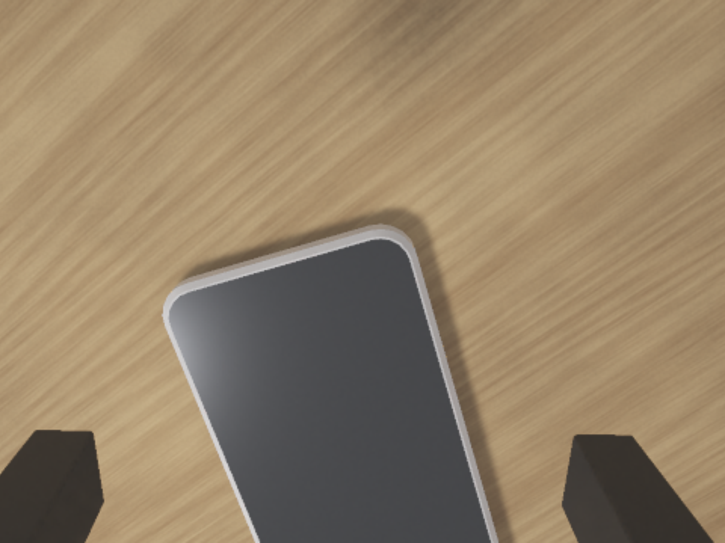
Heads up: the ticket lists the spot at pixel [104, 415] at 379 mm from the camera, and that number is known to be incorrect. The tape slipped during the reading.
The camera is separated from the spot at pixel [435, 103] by 162 mm.
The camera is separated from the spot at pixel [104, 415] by 189 mm.
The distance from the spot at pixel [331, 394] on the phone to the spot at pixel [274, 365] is 17 mm.
